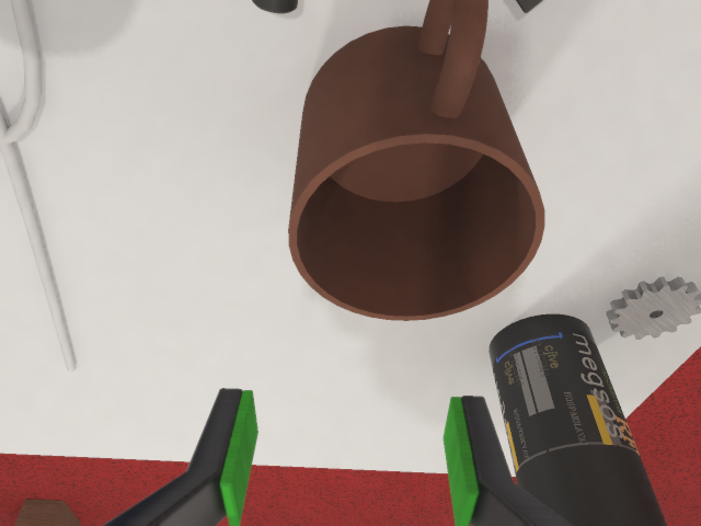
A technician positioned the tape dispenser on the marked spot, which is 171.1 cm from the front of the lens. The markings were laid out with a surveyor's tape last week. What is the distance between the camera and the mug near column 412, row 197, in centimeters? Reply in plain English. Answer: The mug near column 412, row 197 sits 26.2 cm from the camera.
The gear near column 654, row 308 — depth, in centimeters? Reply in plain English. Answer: The range from the camera to the gear near column 654, row 308 is 32.1 cm.
